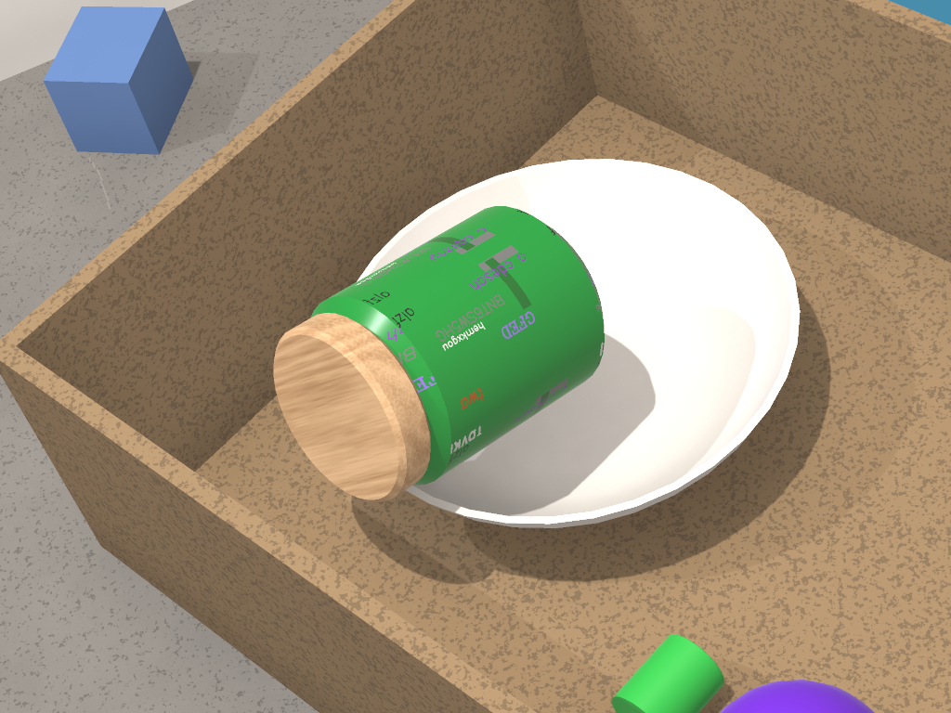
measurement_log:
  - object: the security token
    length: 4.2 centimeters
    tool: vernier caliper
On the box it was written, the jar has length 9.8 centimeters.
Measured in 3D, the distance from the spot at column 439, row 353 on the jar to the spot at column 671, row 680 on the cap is 11 centimeters.
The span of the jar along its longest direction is 9.8 centimeters.
